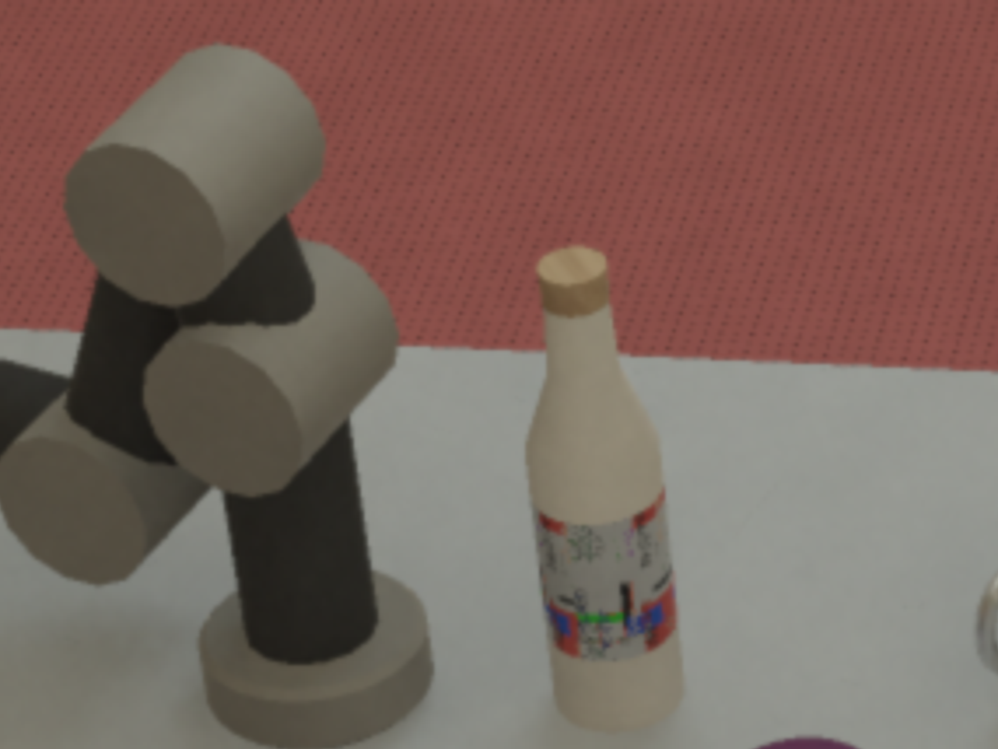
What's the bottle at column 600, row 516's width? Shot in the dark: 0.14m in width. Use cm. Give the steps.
Distance ≈ 246.4 cm
Opposite edges: (529, 497), (662, 483)
Apparent size = sqrt((662 - 529)^2 + (497 - 483)^2) = 134 px
Focal length ≈ 5580 px
Real size = distance * apparent size / focal length = 246.4 * 134 / 5580 = 5.9 cm
